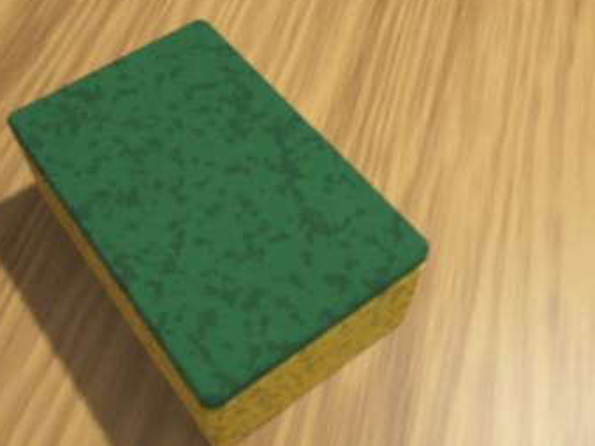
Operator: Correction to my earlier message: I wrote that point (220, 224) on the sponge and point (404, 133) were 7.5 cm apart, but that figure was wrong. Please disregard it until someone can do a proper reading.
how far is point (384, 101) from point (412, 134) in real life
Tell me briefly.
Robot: About 1.7 cm.
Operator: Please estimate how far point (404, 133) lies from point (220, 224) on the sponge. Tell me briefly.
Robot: ~9 cm
